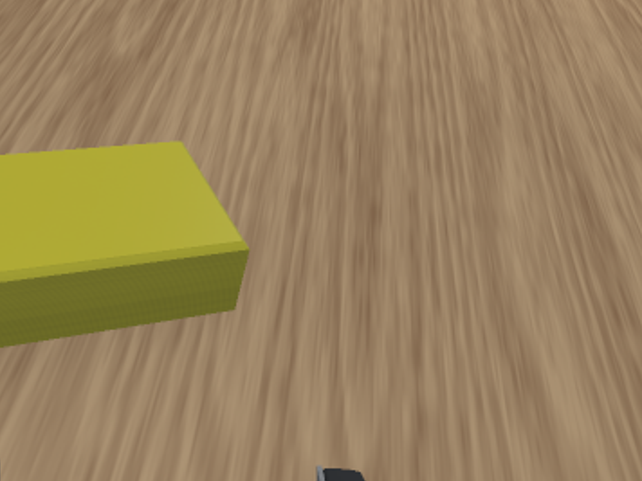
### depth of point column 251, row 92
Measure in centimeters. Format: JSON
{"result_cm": 25.5}

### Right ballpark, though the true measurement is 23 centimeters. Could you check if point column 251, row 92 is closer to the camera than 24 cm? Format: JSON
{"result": true}

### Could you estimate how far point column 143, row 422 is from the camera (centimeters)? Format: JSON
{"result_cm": 13.8}

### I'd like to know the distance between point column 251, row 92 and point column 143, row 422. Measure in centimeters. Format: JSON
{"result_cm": 11.4}

